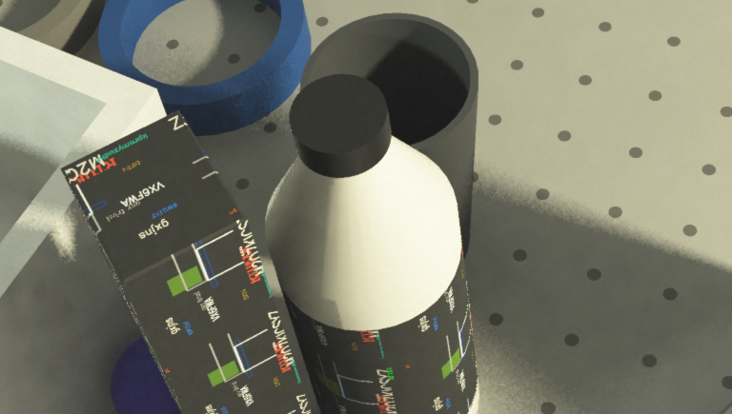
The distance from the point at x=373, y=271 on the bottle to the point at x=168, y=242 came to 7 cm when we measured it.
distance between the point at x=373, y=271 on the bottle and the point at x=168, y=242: 7 cm
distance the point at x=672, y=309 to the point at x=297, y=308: 15 cm
